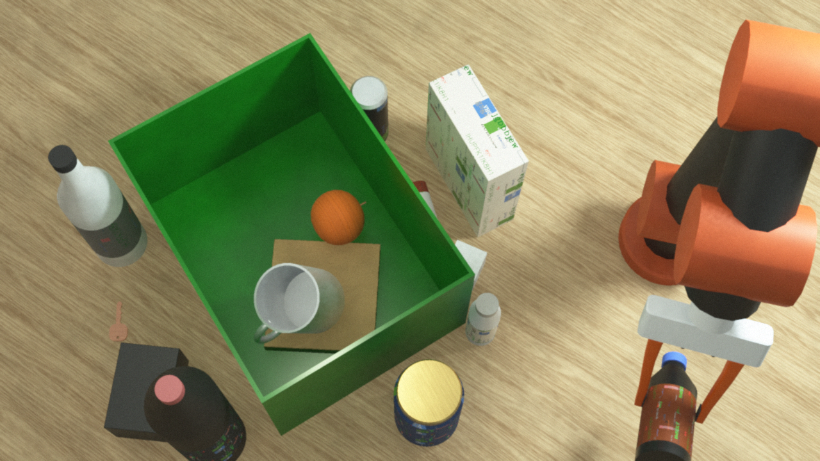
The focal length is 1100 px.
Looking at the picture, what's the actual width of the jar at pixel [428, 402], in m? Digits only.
0.08
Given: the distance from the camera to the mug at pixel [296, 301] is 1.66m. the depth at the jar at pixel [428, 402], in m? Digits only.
1.48
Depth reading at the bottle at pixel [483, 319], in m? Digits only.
1.57
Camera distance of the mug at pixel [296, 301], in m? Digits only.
1.66
